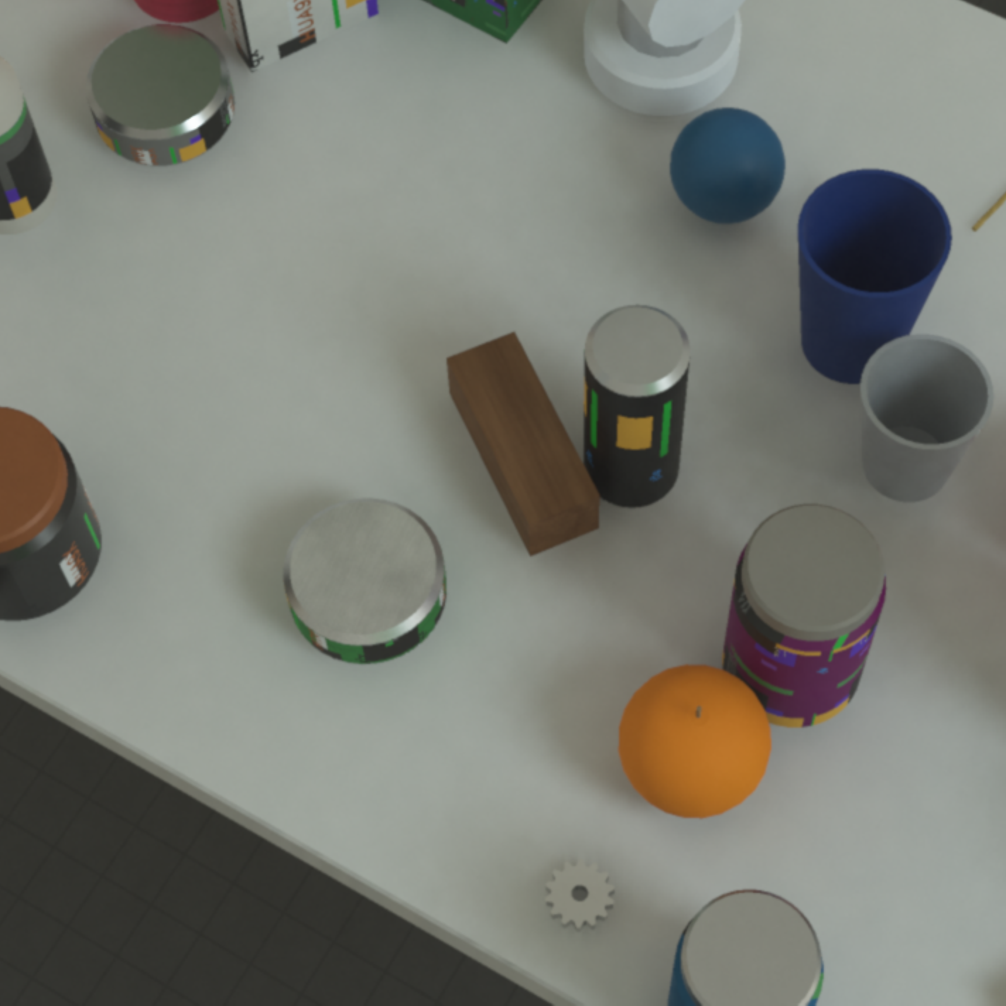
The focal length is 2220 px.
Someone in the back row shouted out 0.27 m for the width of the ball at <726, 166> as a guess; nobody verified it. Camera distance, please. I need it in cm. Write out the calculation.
True span: about 6.5 cm
Edge pixels: (670, 166), (784, 166)
Span in pixels = 784 - 670 = 114 px
Distance from the camera = focal length * true span / span in pixels = 2220 * 6.5 / 114 = 126.6 cm
